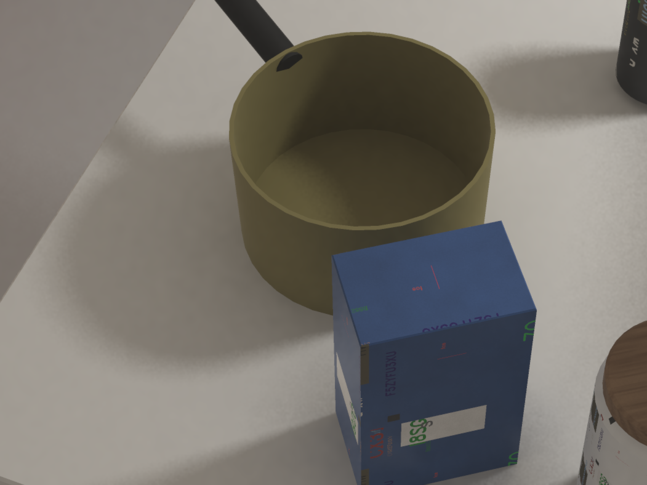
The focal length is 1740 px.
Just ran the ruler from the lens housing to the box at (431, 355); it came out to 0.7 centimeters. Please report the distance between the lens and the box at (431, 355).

Roughly 94.6 centimeters. The 0.7 centimeters figure must have the wrong number or unit.

